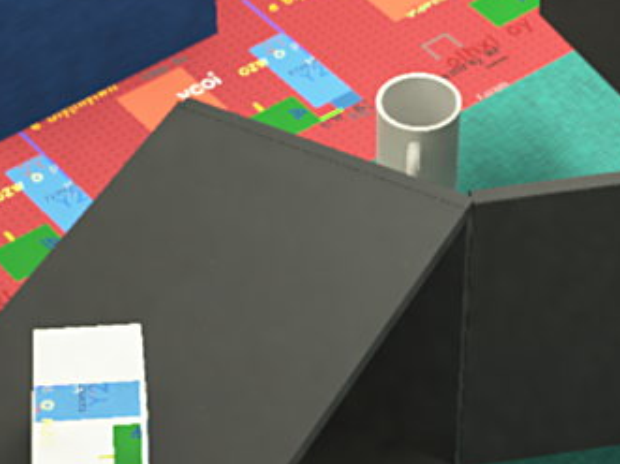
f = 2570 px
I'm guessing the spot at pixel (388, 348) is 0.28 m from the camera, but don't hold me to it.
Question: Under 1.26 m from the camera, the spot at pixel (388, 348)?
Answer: No.

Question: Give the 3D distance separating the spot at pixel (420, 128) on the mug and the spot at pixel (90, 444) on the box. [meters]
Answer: 0.65

